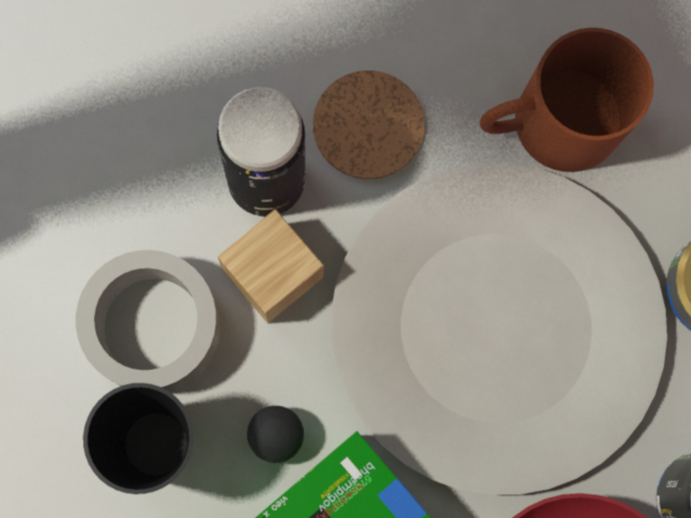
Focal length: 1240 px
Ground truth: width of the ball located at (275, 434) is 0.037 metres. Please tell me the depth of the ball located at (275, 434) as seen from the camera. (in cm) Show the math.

True span = 3.7 cm (given)
Edge pixels: (247, 433), (303, 433)
Span in the image = 303 − 247 = 56 px
Depth = focal length × true span ÷ span in the image = 1240 × 3.7 ÷ 56 = 81.9 cm
